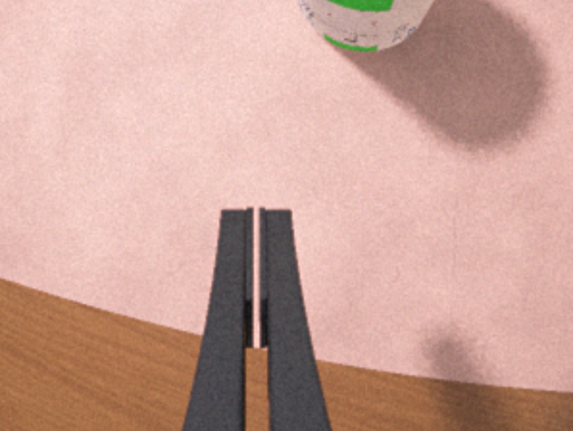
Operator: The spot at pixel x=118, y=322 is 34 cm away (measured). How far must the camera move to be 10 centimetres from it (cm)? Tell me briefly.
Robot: That comes to 24 centimetres.
